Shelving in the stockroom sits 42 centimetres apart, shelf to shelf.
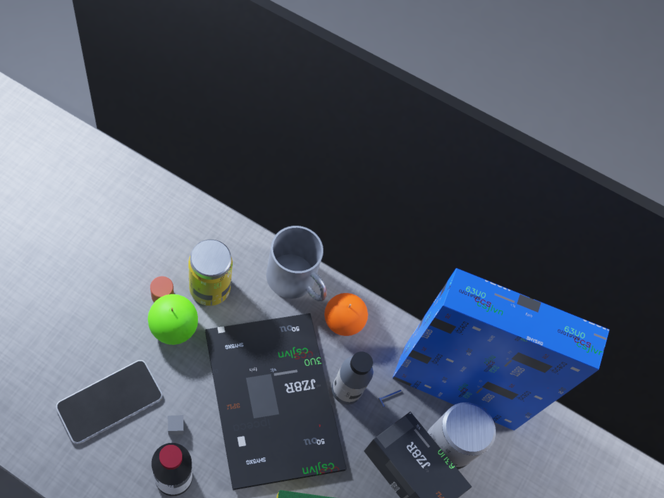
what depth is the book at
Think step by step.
True span ~ 16.7 cm
Edges: (219, 409), (327, 390)
Span in the image = sqrt((327 - 219)**2 + (409 - 390)**2) = 110 px
Focal length ~ 860 px
Distance from the camera = focal length * true span / span in the image = 860 * 16.7 / 110 = 130.6 cm
